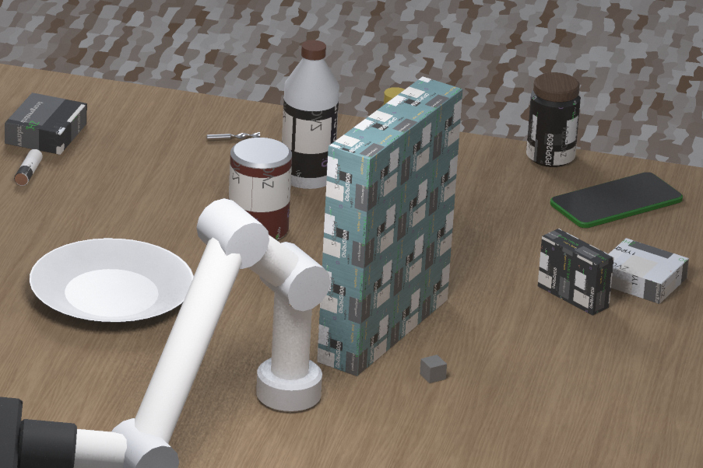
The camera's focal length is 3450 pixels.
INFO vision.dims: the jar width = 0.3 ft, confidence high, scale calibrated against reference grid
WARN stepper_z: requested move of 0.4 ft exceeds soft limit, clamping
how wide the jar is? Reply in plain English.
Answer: Using the given value, 0.3 ft.
